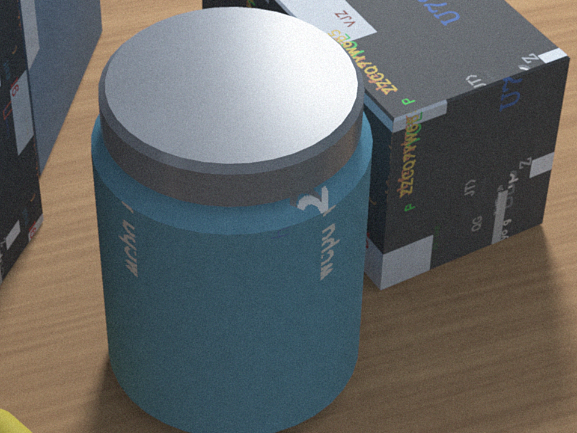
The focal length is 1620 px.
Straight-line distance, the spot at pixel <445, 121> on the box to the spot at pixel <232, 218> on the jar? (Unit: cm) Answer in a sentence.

That's roughly 10.1 cm.

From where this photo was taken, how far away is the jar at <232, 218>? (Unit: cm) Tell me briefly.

About 42.2 cm.

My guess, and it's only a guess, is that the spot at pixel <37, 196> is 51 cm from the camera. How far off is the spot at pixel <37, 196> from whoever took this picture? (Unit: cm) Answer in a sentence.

It's 54.2 cm away.

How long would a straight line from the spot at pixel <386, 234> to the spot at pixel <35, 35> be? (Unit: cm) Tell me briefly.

Roughly 13.5 cm.

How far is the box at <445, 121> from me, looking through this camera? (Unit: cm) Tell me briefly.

Maybe 49.5 cm.

